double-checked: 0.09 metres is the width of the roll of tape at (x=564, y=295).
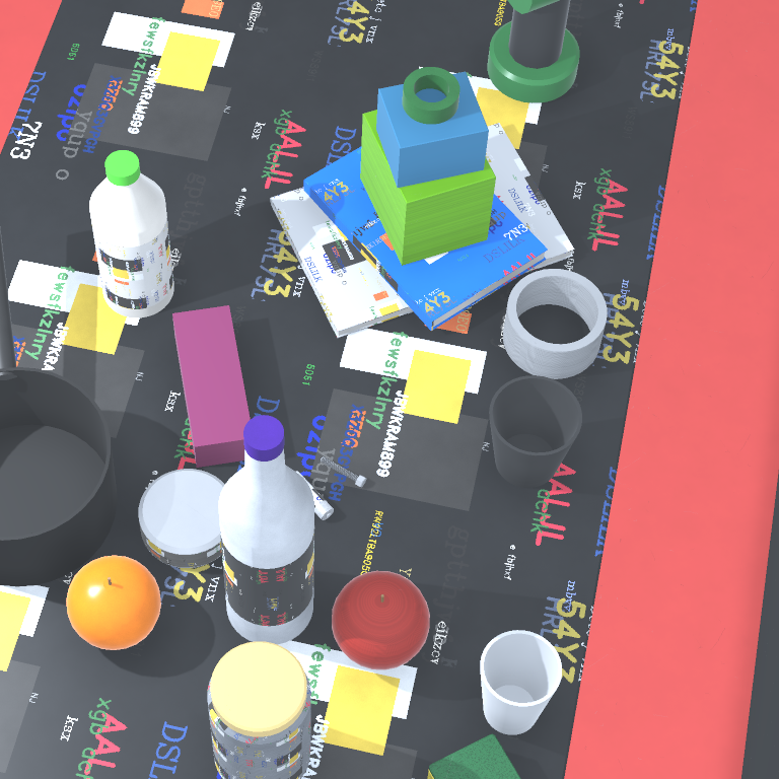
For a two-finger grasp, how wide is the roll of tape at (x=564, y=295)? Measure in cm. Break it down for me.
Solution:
Actual size: about 9.0 cm (from the question)
There's nothing to calculate: the width is 9.0 cm.
